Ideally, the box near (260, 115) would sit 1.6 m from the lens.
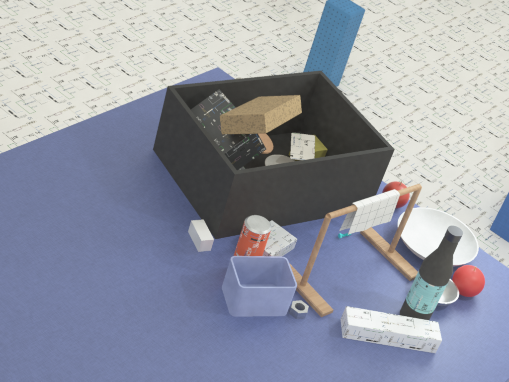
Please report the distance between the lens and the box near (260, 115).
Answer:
2.03 m
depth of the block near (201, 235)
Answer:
2.04 m
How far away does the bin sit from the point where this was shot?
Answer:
2 m
